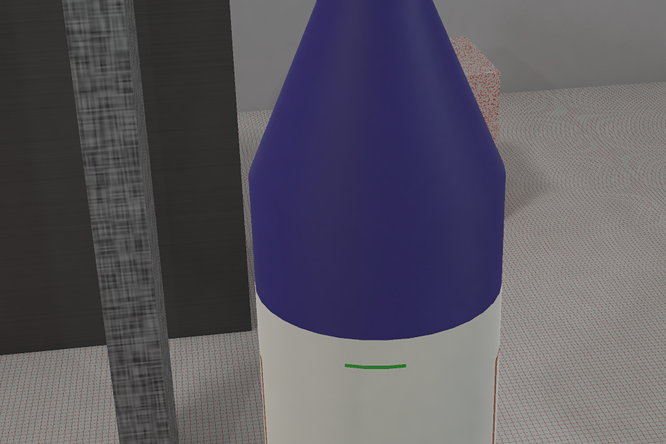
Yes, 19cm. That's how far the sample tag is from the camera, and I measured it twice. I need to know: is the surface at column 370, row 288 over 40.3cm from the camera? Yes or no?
no

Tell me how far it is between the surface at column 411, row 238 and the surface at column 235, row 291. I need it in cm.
189.1cm

